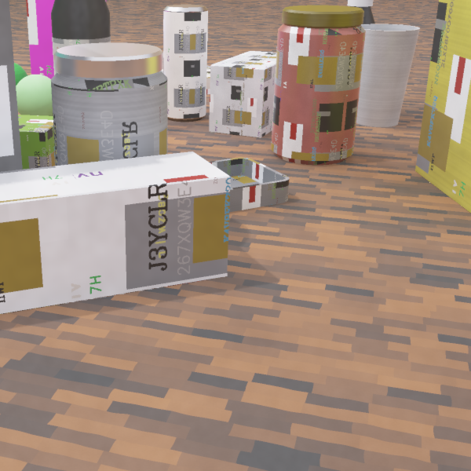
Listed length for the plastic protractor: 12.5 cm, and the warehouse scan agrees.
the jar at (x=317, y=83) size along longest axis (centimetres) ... 14.8
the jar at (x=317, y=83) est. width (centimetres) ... 8.1
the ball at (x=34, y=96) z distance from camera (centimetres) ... 84.7
